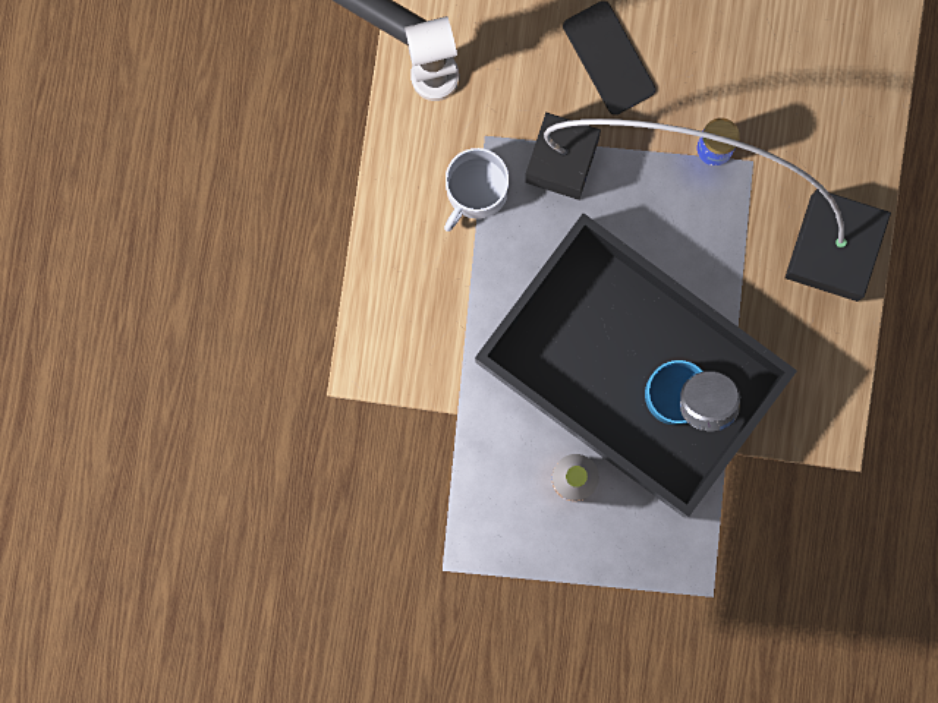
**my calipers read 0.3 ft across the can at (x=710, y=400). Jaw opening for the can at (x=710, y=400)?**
0.3 ft

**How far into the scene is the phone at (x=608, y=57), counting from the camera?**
15.6 ft

